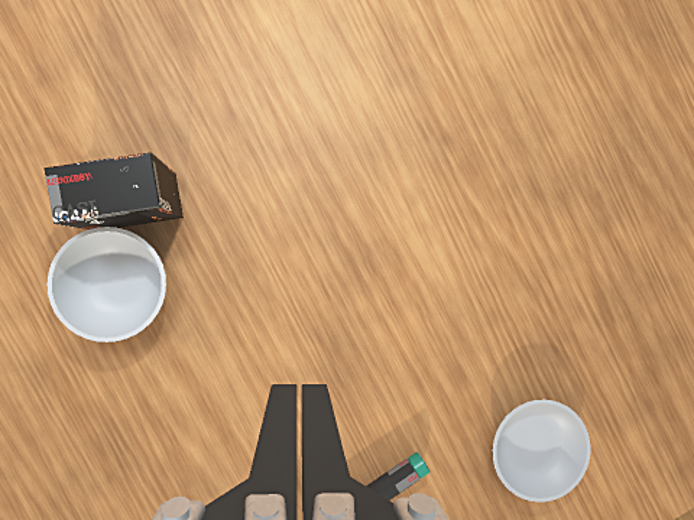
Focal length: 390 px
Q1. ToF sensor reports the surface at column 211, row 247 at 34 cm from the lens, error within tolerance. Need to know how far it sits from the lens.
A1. 34 cm

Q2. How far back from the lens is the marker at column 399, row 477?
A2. About 35.1 cm

